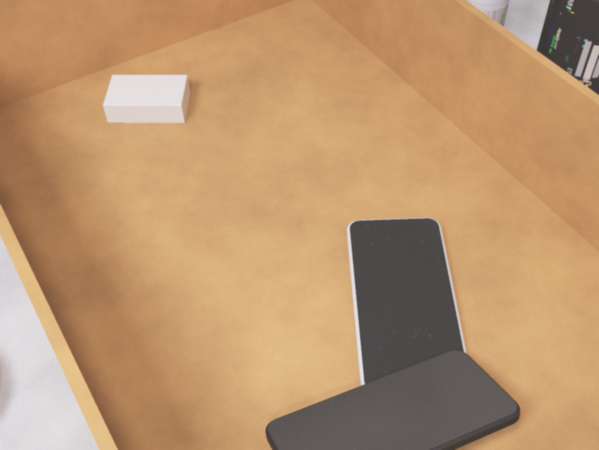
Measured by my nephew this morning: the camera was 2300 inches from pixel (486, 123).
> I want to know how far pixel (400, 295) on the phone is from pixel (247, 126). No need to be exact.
9 inches
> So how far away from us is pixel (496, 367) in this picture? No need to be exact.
Depth: 20 inches.
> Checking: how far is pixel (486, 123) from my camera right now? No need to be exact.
That 2300 inches doesn't fit this picture. I'd estimate 25 inches.
